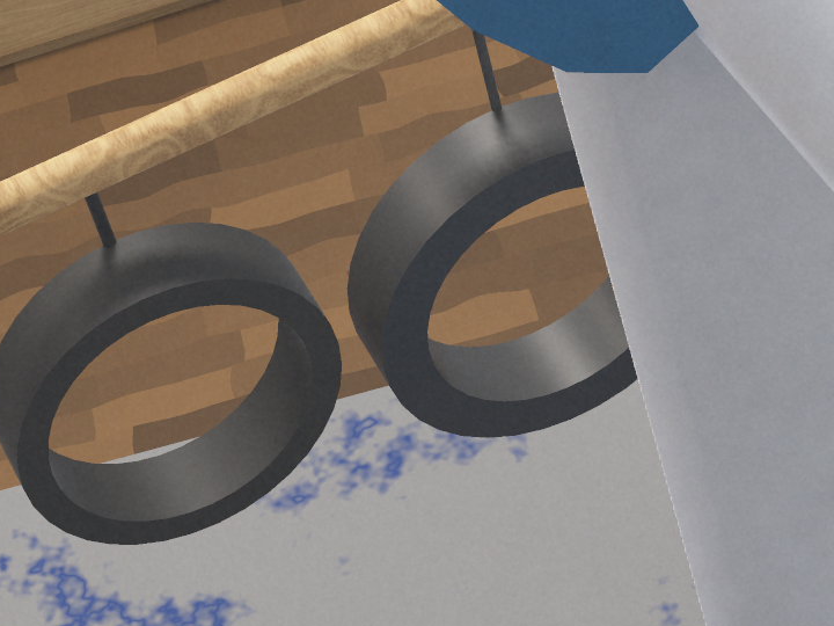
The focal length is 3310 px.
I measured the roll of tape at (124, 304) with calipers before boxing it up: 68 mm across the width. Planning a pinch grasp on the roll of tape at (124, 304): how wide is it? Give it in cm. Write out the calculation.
Real span = 6.8 cm (as stated)
There's nothing to calculate: the width is 6.8 cm.
